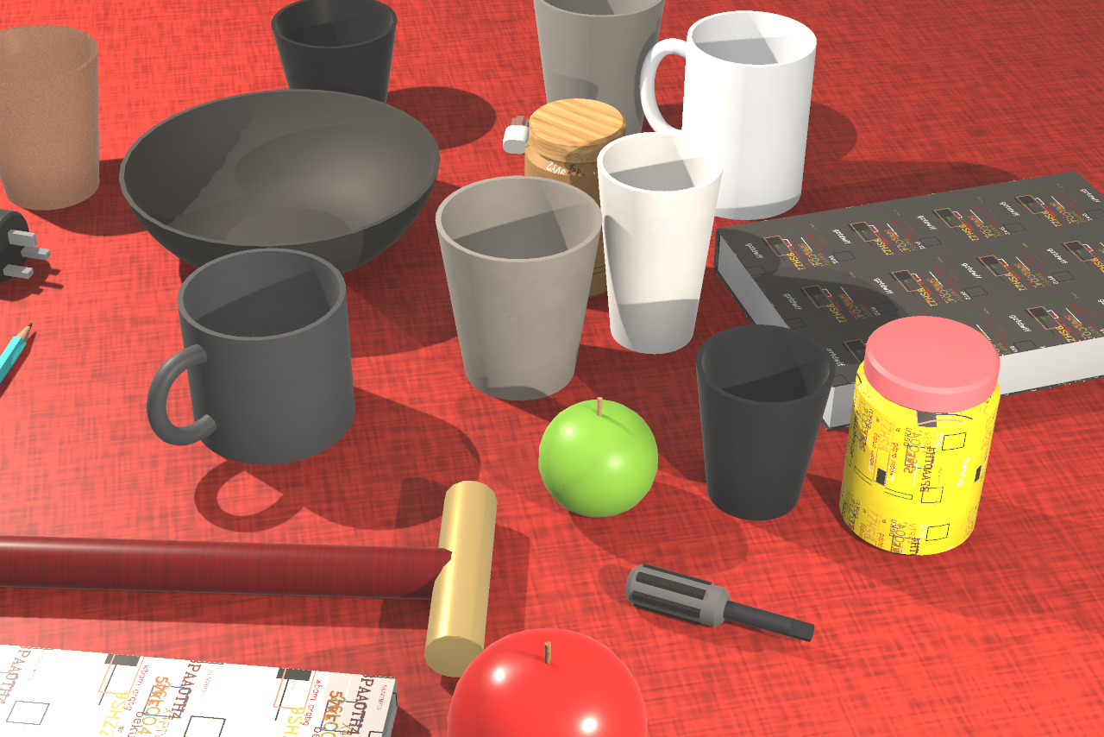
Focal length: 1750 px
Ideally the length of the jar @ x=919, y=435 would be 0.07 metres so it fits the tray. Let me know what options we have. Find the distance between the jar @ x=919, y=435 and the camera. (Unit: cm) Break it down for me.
Physical size ~ 11.9 cm
Opposite edges: (904, 554), (938, 316)
Apparent size = sqrt((938 - 904)**2 + (554 - 316)**2) = 240 px
Depth = focal length * physical size / apparent size = 1750 * 11.9 / 240 = 86.8 cm
